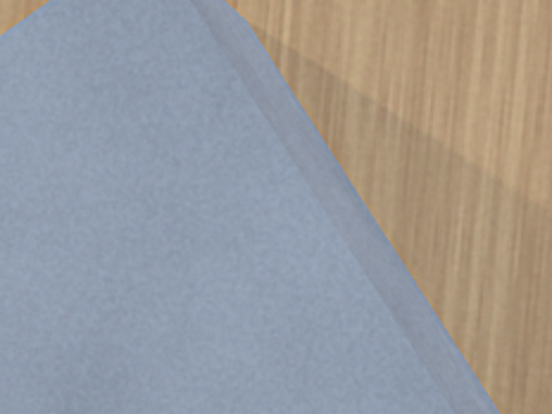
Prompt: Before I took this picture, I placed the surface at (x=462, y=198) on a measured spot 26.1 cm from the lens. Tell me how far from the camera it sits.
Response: 26.1 cm

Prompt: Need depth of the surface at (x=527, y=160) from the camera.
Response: 25.9 cm

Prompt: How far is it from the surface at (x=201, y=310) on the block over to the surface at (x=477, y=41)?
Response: 12.2 cm

